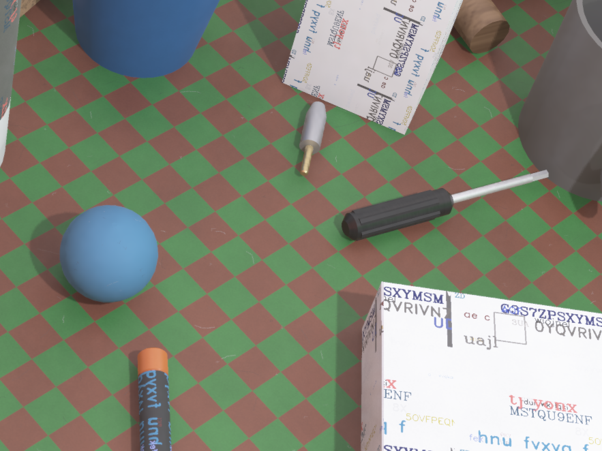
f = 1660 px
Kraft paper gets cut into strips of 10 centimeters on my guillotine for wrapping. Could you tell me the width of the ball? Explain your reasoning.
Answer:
Distance ≈ 72.1 cm
Opposite edges: (68, 280), (149, 226)
Apparent size = sqrt((149 - 68)^2 + (280 - 226)^2) = 97 px
True size = distance * apparent size / focal length = 72.1 * 97 / 1660 = 4.2 cm
